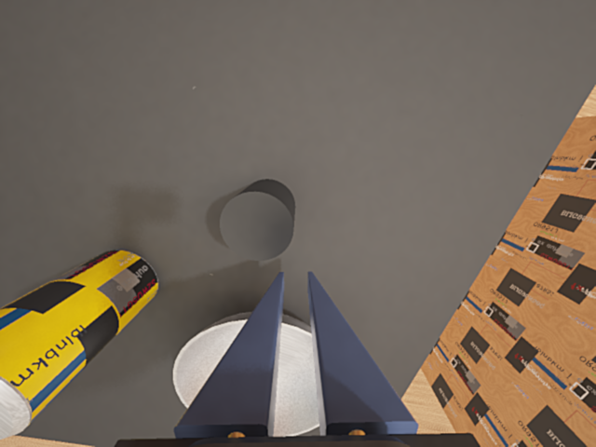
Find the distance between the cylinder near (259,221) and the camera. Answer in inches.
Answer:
5.6 in.
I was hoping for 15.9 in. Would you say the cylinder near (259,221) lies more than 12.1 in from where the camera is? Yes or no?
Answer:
No.
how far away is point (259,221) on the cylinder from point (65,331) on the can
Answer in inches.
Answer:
5.7 in.
